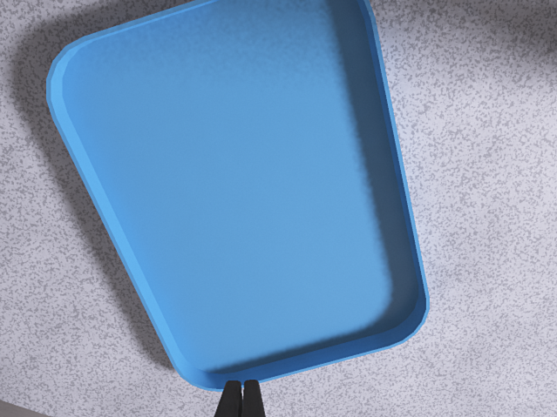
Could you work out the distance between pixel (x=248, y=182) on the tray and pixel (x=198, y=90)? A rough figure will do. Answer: Approximately 0.06 metres
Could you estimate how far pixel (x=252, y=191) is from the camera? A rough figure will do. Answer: Approximately 0.29 metres
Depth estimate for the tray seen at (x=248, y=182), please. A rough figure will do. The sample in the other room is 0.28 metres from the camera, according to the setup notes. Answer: Approximately 0.29 metres
